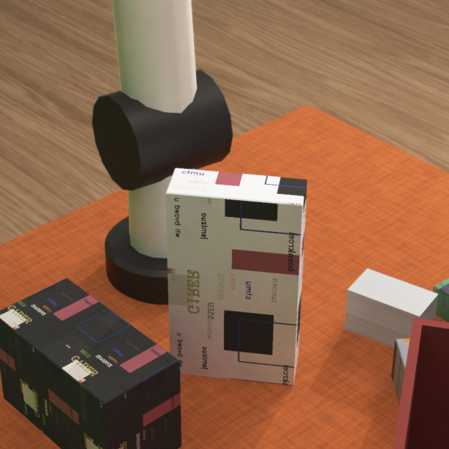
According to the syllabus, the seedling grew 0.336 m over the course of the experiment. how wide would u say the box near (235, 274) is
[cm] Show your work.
Depth ≈ 87.0 cm
Endpoints: (168, 273), (301, 280)
Apparent size = √((301 - 168)² + (280 - 273)²) = 133 px
Focal length ≈ 1210 px
Actual size = depth · apparent size / focal length = 87.0 · 133 / 1210 = 9.6 cm
